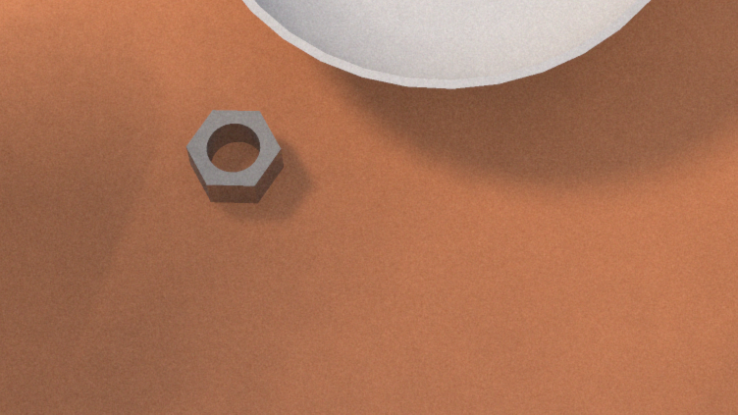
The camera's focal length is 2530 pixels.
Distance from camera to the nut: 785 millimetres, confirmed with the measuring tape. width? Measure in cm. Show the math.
Depth = 78.5 cm (given)
Opposite edges: (188, 156), (282, 156)
Apparent span = 282 - 188 = 94 px
True span = depth * apparent span / focal length = 78.5 * 94 / 2530 = 2.9 cm
